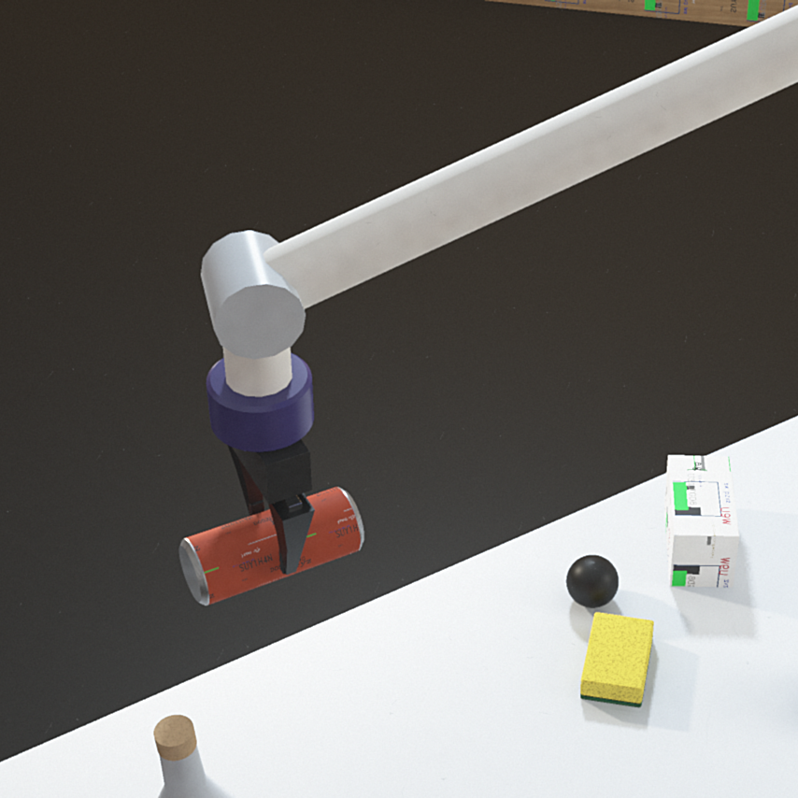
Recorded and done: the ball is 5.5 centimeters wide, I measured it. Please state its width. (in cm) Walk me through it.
Real span = 5.5 cm (from the question)
So the width is 5.5 cm.
